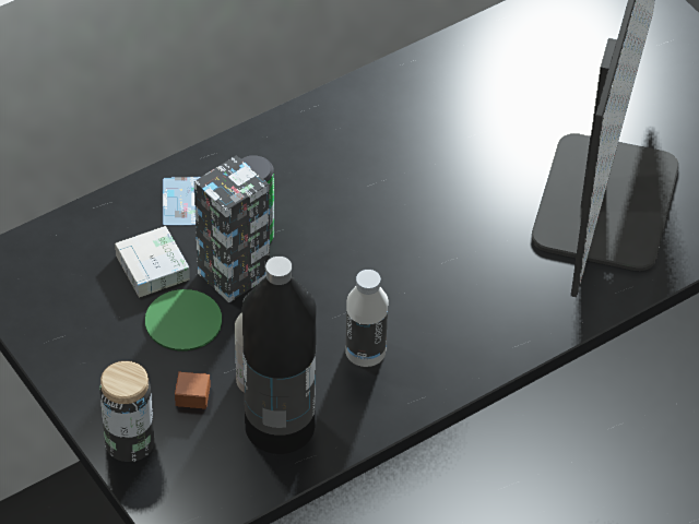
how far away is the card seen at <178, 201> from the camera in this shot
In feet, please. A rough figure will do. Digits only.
11
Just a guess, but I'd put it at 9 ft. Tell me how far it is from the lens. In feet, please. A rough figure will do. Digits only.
11
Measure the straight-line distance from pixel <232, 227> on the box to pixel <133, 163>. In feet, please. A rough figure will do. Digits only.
2
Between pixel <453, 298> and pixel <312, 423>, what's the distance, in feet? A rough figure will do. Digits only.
1
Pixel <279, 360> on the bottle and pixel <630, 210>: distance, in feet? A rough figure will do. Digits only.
2
